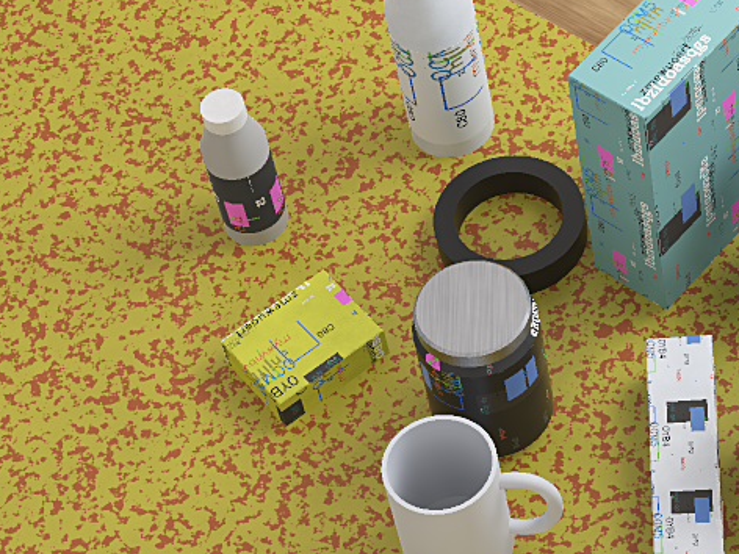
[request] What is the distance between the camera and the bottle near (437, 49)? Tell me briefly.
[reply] Somewhere near 1.88 meters.
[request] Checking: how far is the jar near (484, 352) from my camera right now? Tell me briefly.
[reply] 1.73 meters, roughly.
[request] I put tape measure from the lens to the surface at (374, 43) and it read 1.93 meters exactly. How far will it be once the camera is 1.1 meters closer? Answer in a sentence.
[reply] It works out to 0.83 meters.
